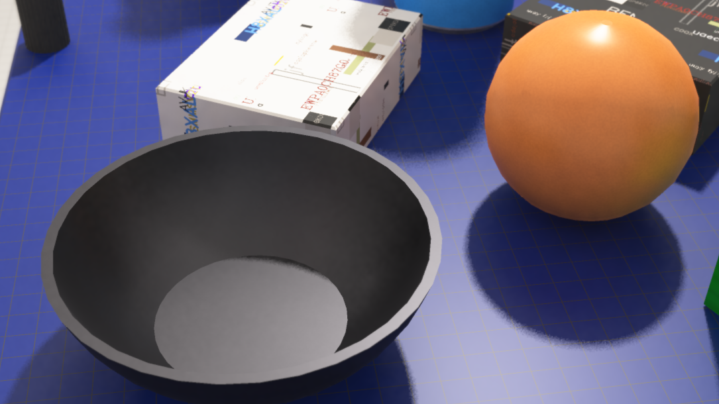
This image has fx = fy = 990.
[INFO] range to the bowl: 304mm
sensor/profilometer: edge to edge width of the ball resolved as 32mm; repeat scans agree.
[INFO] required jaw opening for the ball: 32mm
